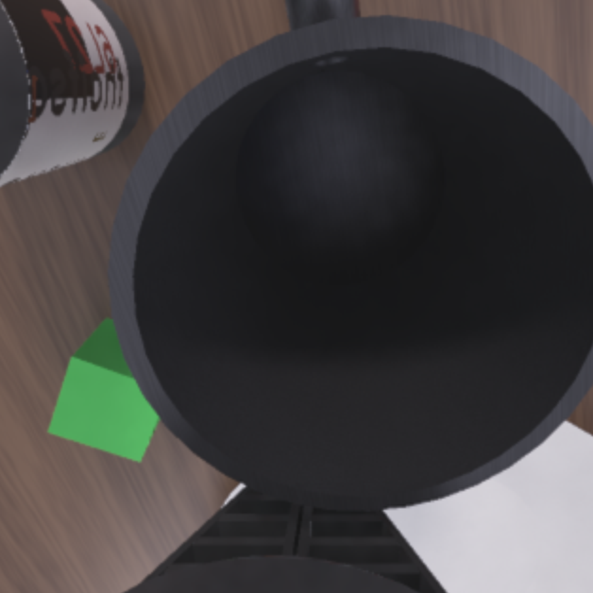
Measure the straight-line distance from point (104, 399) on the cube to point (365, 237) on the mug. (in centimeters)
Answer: 9
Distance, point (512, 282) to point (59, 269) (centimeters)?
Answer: 14
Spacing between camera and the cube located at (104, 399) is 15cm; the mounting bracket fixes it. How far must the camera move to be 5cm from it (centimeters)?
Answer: 10
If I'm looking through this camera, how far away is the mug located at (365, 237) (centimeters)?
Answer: 15
